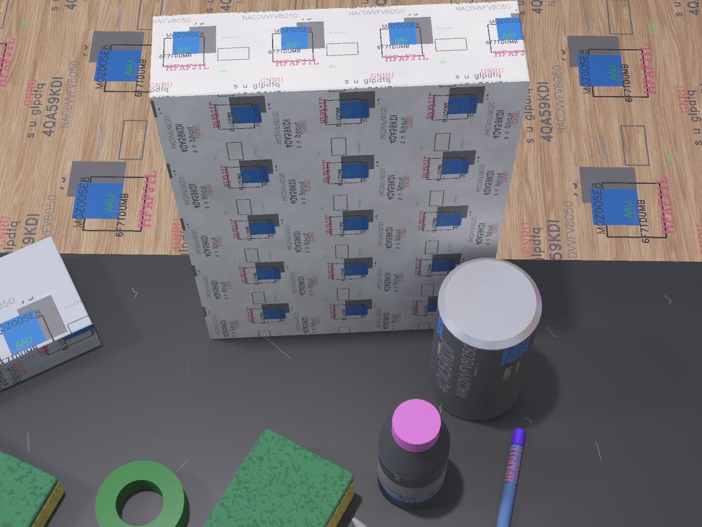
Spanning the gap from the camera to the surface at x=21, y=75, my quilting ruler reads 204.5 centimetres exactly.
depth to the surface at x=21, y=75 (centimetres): 204.5
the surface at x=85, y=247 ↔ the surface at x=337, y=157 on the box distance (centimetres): 126.1
